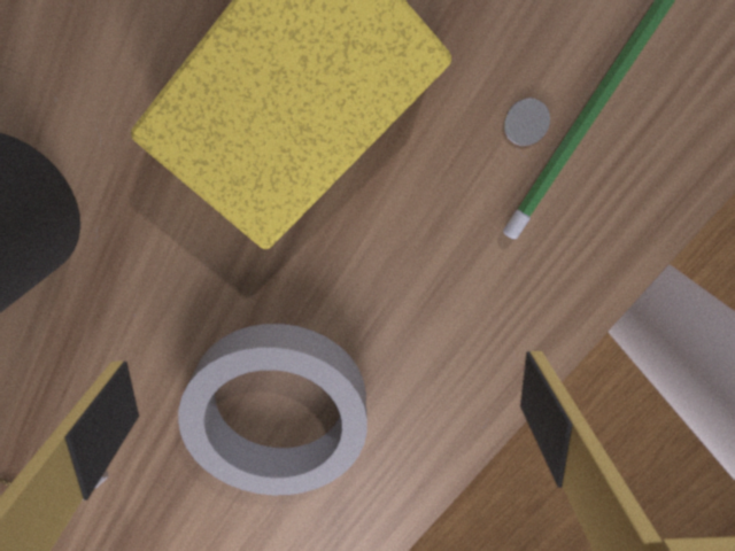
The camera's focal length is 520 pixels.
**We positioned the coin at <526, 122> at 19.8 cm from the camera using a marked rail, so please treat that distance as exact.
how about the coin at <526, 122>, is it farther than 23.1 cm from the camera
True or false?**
False

